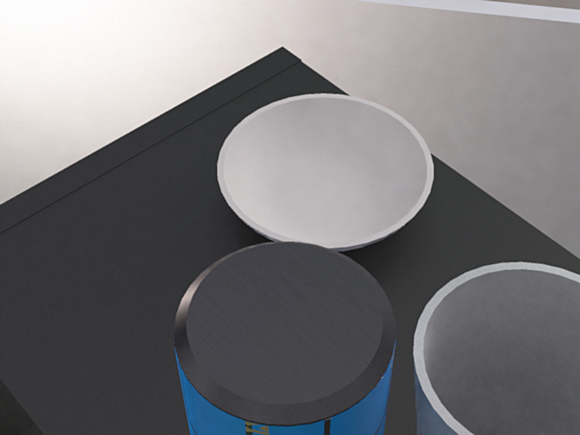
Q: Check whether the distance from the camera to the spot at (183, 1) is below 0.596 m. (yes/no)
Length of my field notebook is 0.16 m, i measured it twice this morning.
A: No.
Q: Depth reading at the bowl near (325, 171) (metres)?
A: 0.483 m.
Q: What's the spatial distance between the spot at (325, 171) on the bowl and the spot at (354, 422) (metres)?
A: 0.226 m.
